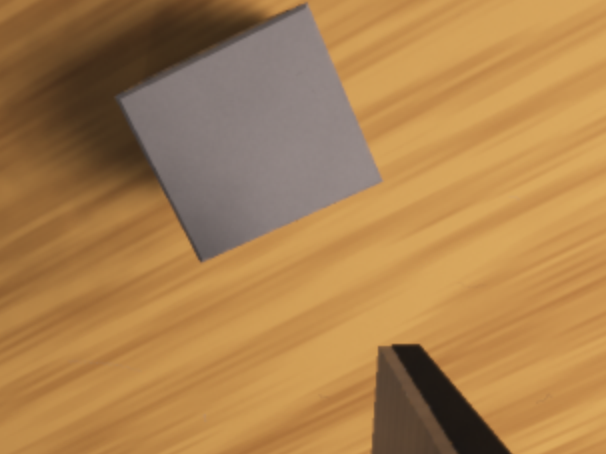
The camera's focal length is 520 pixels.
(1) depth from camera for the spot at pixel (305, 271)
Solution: 16.2 centimeters
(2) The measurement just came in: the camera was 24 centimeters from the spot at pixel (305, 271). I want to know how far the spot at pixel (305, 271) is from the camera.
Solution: 24 centimeters
